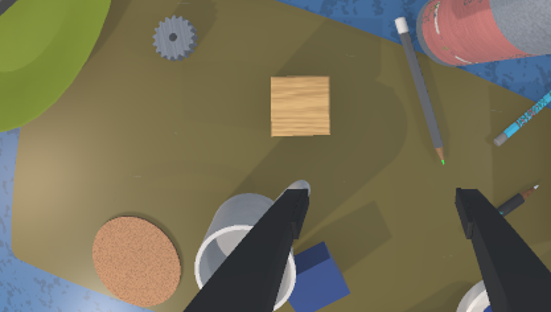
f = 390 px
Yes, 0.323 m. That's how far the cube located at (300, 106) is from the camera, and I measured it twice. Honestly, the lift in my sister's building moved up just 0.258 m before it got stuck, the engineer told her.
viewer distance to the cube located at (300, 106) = 0.323 m
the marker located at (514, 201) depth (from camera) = 0.375 m
